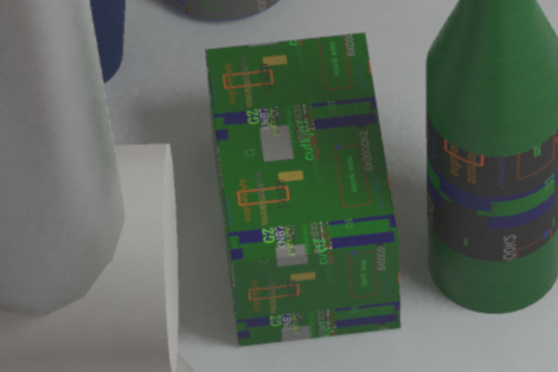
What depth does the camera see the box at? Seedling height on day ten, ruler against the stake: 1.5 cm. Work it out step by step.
True size ≈ 7.3 cm
Endpoints: (221, 198), (388, 178)
Apparent size = √((388 − 221)² + (198 − 178)²) = 168 px
Focal length ≈ 3690 px
Distance = focal length × true size / apparent size = 3690 × 7.3 / 168 = 160.3 cm
